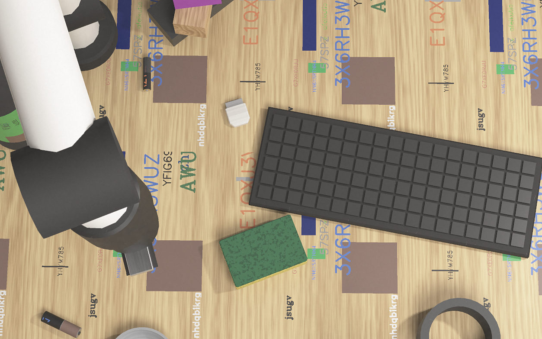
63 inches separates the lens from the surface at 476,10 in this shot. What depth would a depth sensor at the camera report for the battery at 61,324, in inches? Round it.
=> 59 inches
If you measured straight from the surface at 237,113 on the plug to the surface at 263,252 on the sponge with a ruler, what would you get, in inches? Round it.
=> 8 inches
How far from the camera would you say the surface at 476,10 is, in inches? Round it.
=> 63 inches
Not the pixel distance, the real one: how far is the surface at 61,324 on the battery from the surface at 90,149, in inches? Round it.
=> 25 inches
